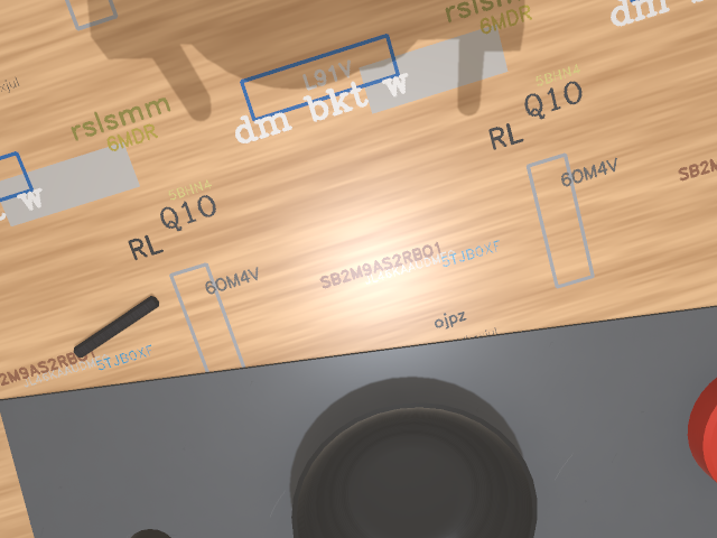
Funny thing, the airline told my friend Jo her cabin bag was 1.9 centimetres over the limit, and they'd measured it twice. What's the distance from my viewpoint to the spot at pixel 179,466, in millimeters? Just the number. 383
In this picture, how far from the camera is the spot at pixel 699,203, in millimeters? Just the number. 358
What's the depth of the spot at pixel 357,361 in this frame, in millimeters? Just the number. 371
